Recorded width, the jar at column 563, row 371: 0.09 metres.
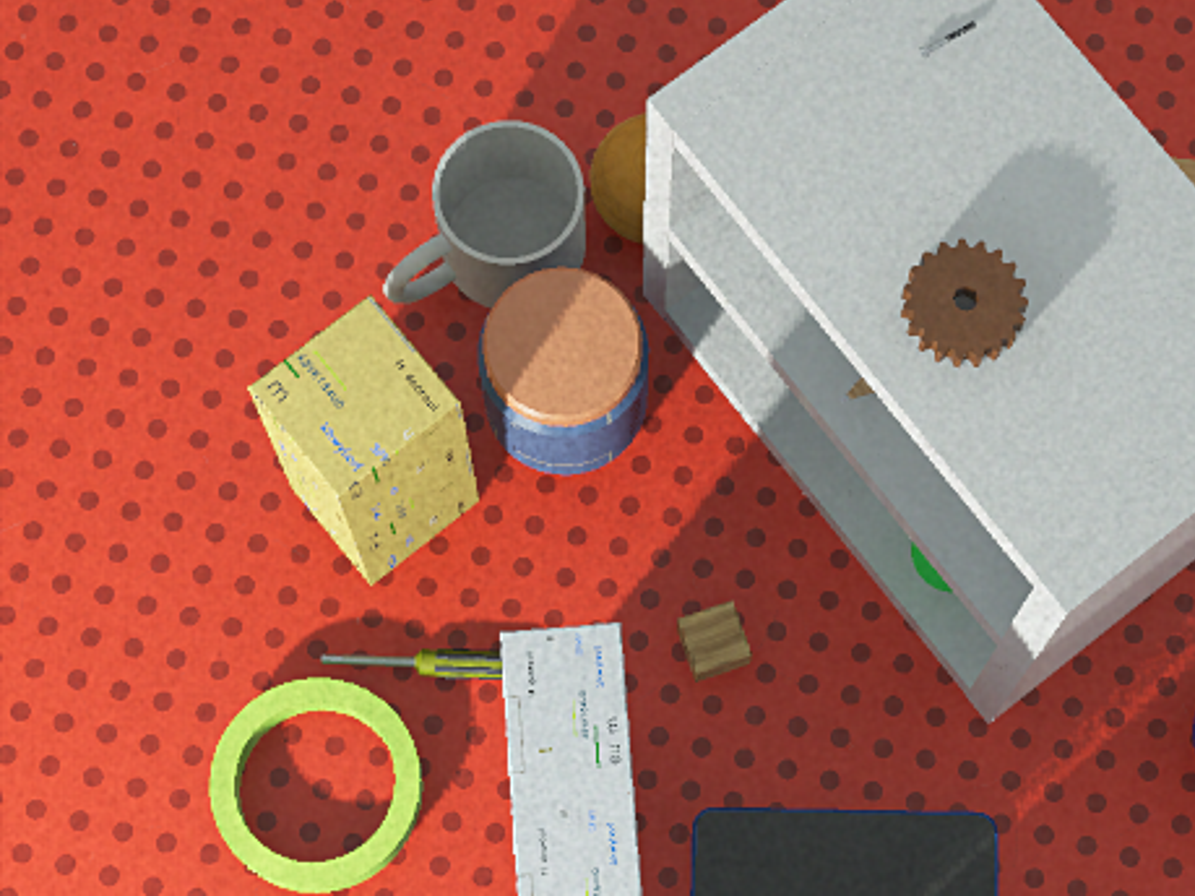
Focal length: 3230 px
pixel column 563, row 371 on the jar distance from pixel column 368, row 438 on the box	0.16 metres.
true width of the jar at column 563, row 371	0.09 metres.
